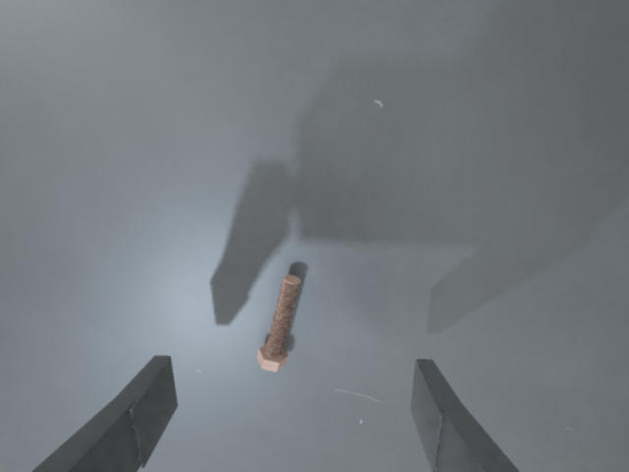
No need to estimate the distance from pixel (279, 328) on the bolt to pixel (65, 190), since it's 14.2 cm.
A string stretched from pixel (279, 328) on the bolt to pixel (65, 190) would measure 14.2 cm.
